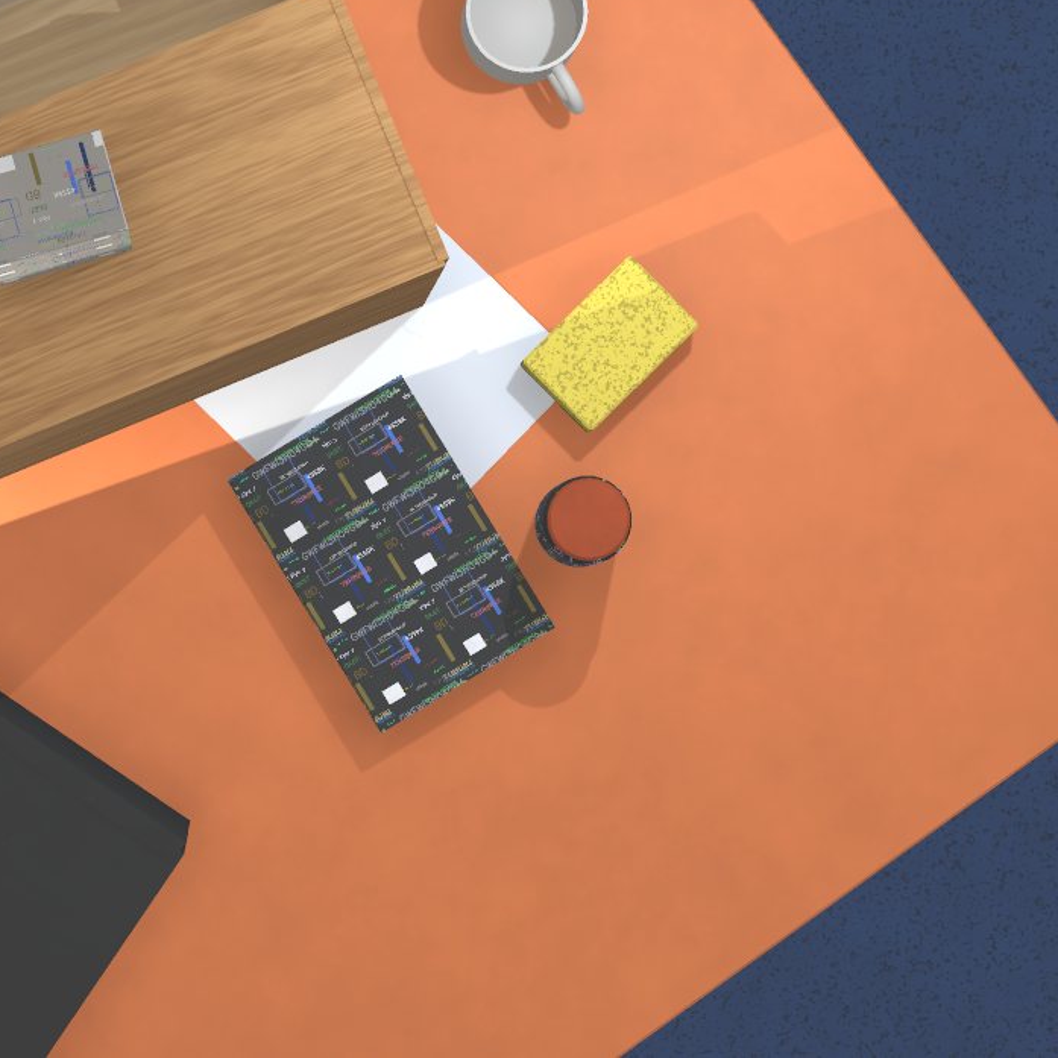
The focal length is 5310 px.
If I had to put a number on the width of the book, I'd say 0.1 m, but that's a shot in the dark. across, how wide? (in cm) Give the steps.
Depth ≈ 378.8 cm
Opposite edges: (303, 606), (477, 500)
Apparent span = sqrt((477 - 303)^2 + (606 - 500)^2) = 204 px
Physical span = depth * apparent span / focal length = 378.8 * 204 / 5310 = 14.6 cm
